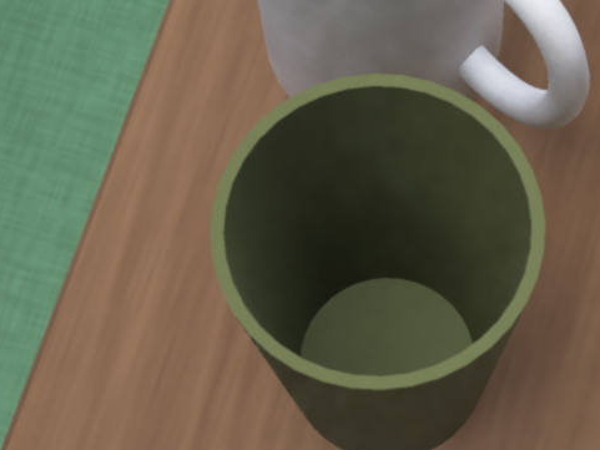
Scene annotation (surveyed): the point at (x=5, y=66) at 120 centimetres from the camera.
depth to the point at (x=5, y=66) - 120 centimetres
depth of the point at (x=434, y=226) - 49 centimetres
